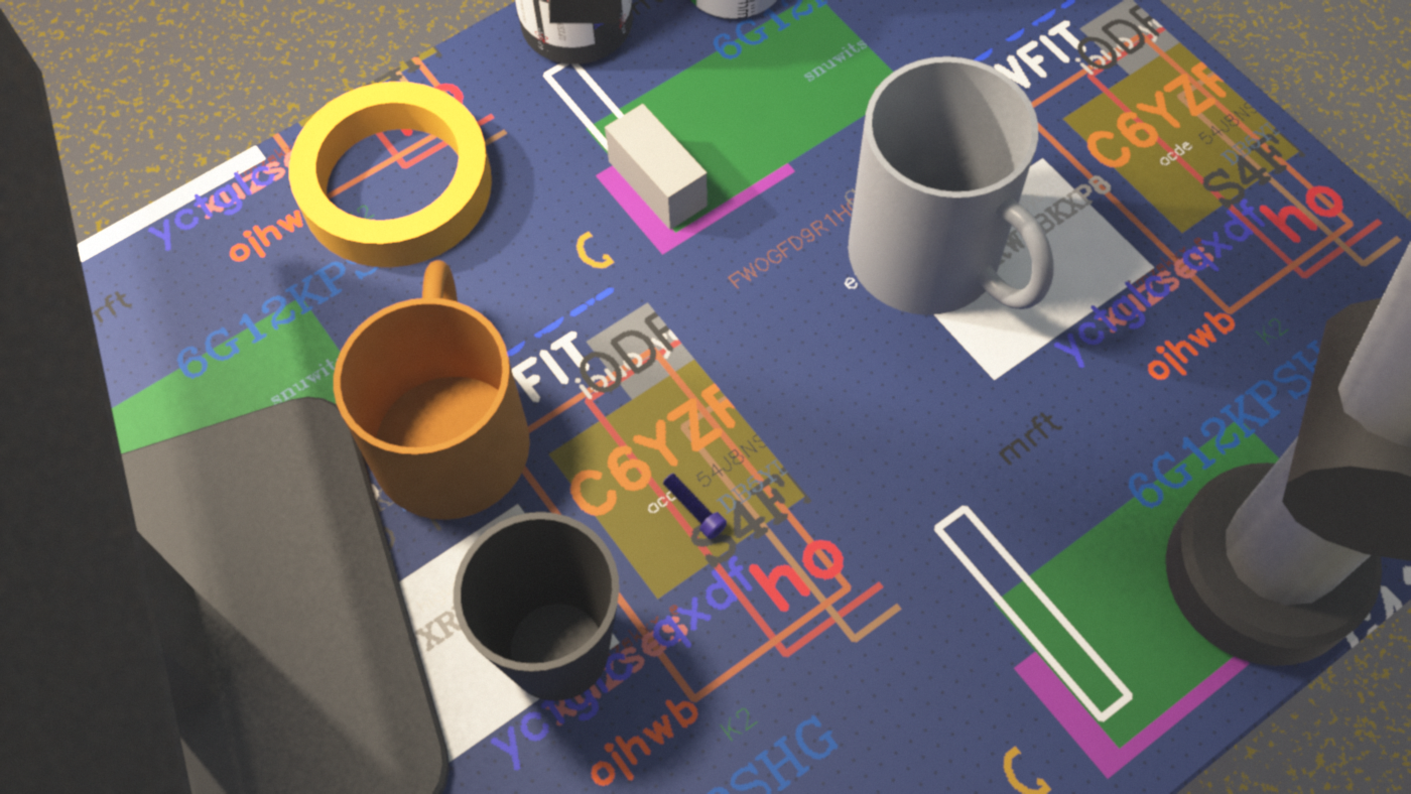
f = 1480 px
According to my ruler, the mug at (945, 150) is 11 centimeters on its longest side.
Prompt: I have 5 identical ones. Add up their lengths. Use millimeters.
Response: 550

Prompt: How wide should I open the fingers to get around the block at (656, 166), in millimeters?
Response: 29

